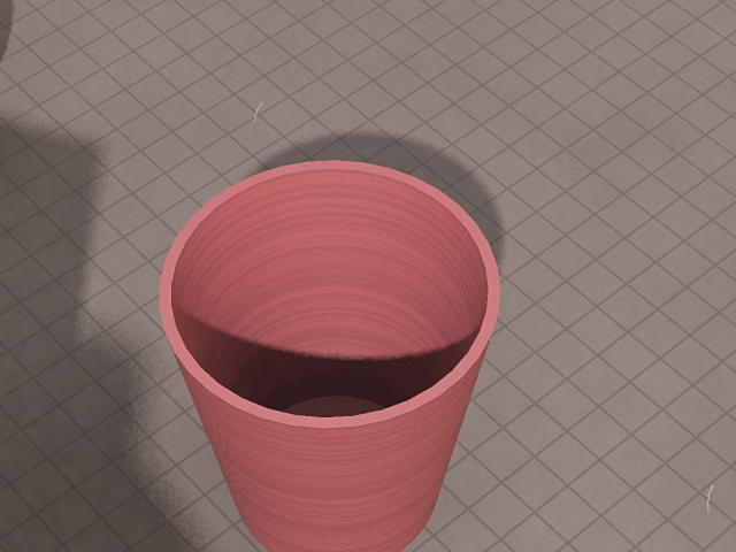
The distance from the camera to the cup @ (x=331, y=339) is 512 millimeters.
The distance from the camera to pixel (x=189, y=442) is 523 millimeters.
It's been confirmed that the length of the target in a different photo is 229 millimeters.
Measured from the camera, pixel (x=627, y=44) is 627 millimeters away.
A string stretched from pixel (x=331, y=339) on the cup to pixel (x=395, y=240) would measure 46 millimeters.
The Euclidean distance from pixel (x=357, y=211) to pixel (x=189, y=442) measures 94 millimeters.
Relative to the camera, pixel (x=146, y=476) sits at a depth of 515 millimeters.
